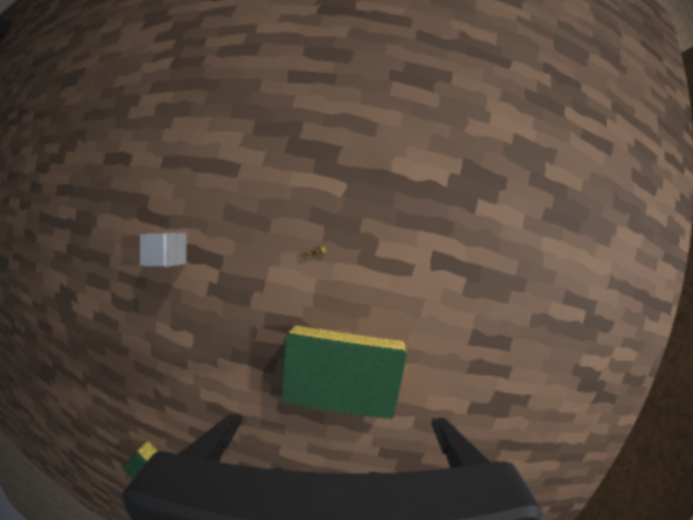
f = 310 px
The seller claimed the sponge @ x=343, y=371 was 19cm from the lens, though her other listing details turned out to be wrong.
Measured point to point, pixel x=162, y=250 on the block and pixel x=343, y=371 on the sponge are 19cm apart.
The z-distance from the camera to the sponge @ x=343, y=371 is 24cm.
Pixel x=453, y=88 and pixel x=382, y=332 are 23cm apart.
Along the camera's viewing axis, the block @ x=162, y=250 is 24cm out.
